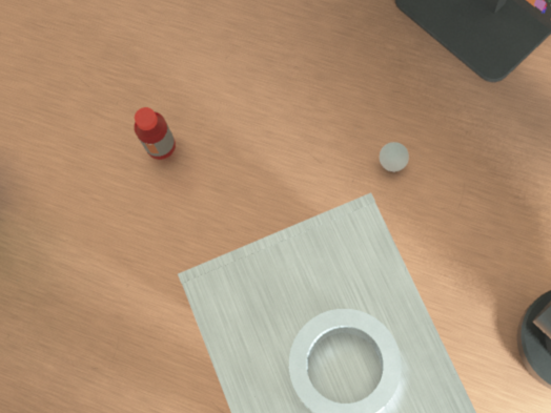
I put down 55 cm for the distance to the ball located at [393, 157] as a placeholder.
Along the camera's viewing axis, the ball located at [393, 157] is 119 cm out.
